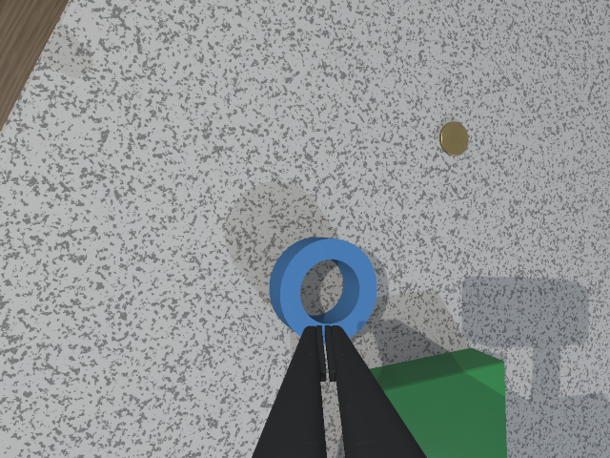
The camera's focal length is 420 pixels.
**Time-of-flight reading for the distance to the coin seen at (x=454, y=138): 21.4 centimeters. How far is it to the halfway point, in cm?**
10.7 centimeters

